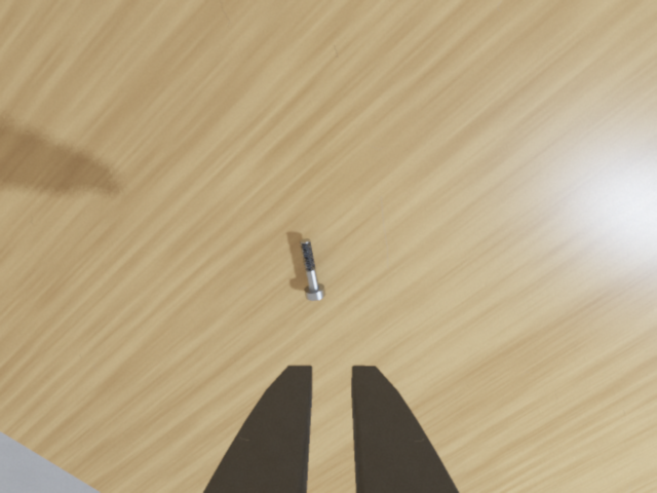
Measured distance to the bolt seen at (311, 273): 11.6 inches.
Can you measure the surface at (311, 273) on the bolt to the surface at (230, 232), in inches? Approx. 2.5 inches
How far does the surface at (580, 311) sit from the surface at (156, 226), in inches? Approx. 12.5 inches
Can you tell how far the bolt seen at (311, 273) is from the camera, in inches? 11.6 inches
